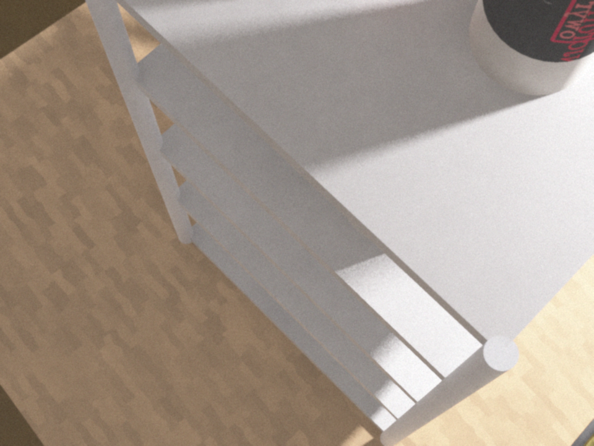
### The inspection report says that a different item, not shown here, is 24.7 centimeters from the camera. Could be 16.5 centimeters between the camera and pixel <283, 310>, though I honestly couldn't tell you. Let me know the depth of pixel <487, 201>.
Around 50 centimeters

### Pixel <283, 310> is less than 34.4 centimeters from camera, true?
No

